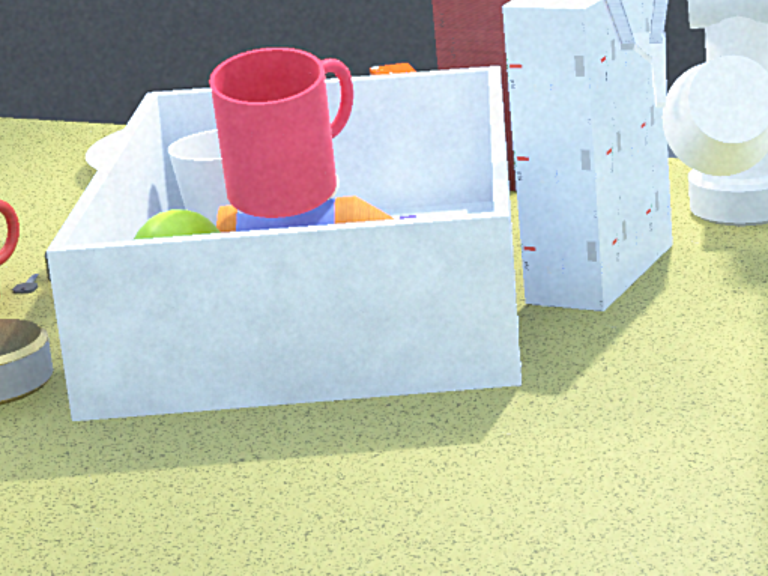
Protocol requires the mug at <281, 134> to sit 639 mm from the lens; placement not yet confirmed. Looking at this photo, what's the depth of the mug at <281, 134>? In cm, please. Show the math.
Physical size ≈ 9.1 cm
Edge pixels: (218, 133), (338, 133)
Size in pixels = 338 - 218 = 120 px
Focal length ≈ 1890 px
Depth = focal length · physical size / size in pixels = 1890 · 9.1 / 120 = 143.3 cm
